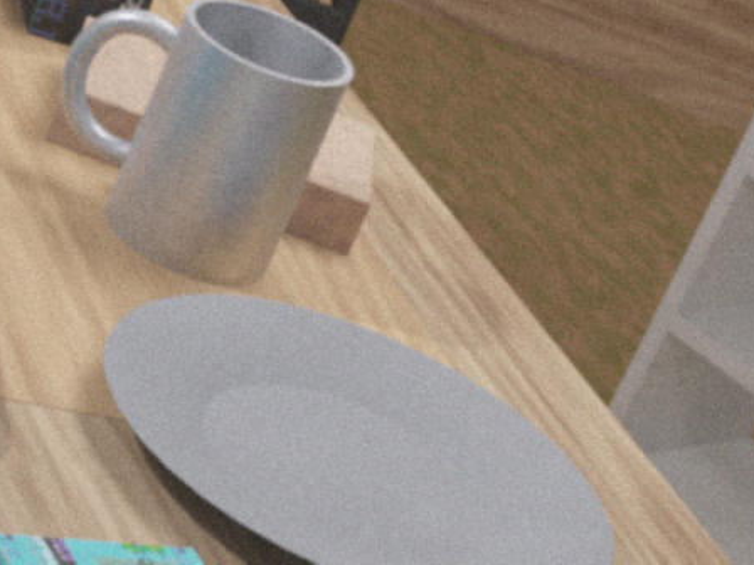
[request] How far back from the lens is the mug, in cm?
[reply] The camera is 120.4 cm from the mug.
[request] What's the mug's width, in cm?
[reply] I'd estimate 10.5 cm.
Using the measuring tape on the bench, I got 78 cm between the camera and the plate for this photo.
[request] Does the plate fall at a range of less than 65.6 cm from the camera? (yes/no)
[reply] No
